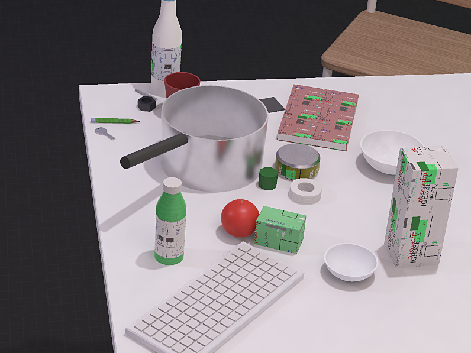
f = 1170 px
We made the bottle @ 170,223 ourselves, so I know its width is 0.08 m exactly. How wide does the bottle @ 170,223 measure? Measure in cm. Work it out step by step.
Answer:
True size ≈ 8.0 cm (your figure)
Answer: 8.0 cm
